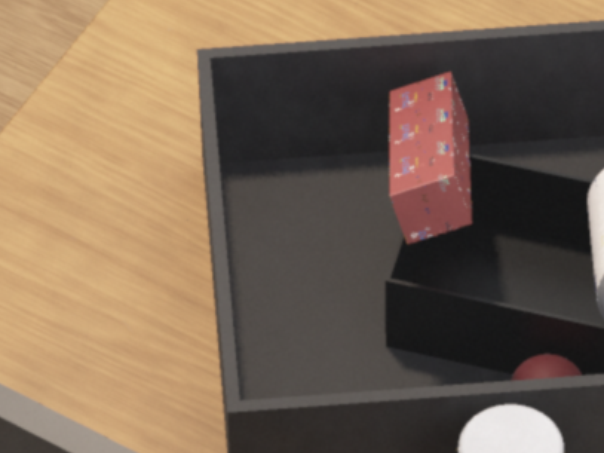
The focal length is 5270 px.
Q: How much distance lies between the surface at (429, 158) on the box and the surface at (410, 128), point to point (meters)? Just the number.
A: 0.07
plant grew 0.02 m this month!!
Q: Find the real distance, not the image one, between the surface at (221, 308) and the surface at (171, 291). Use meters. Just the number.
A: 0.16
